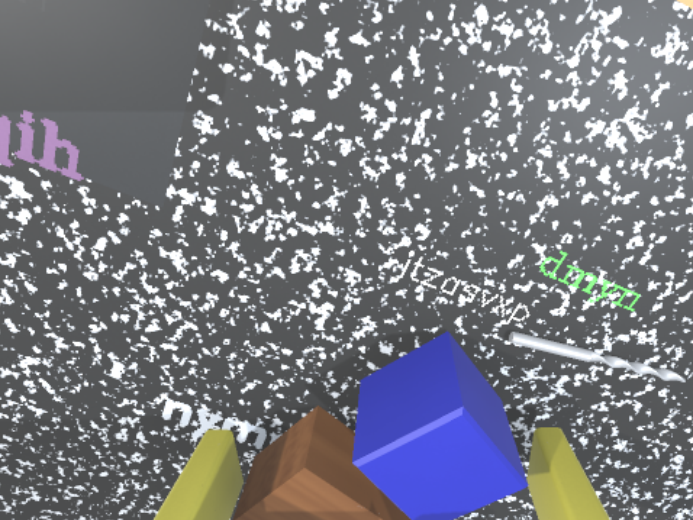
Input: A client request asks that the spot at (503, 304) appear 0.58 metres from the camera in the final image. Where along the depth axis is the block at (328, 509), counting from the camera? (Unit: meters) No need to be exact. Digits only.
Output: 0.12
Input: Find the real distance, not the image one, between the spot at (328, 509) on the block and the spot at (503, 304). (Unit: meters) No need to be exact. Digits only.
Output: 0.07
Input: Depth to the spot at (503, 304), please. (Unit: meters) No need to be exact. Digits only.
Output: 0.11
